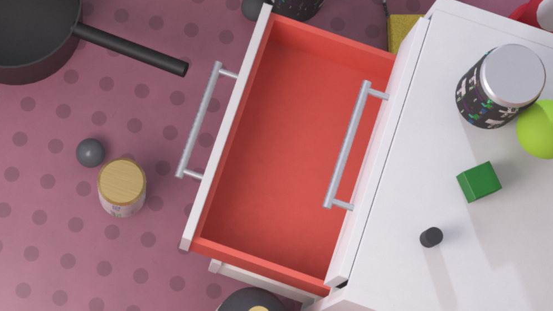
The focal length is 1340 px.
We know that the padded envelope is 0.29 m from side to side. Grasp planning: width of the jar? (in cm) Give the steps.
Depth ≈ 140.4 cm
Edge pixels: (477, 62), (523, 110)
Apparent size = √((523 − 477)² + (110 − 62)²) = 66 px
Actual size = depth × apparent size ÷ focal length = 140.4 × 66 ÷ 1340 = 6.9 cm
